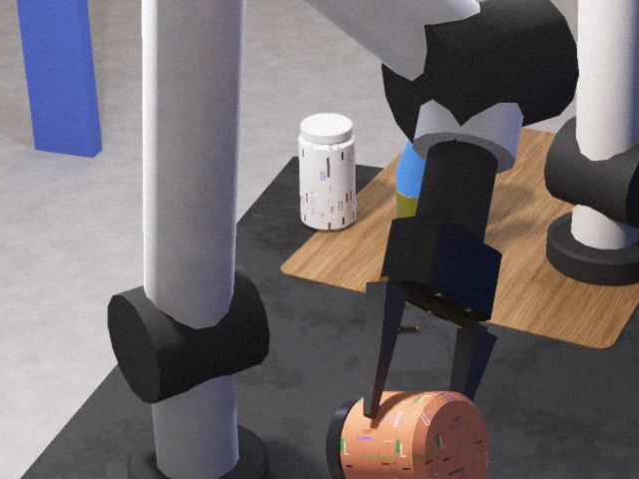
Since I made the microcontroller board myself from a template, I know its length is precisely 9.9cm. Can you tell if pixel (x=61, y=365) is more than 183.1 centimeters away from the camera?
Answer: Yes
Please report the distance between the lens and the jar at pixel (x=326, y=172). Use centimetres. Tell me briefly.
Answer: I'd say 181.9 centimeters.
